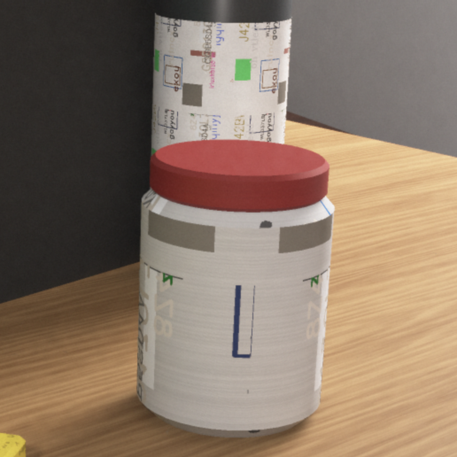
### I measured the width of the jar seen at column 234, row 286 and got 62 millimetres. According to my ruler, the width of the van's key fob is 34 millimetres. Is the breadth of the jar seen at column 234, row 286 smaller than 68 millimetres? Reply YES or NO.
YES.

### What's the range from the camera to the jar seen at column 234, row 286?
Around 410 millimetres.

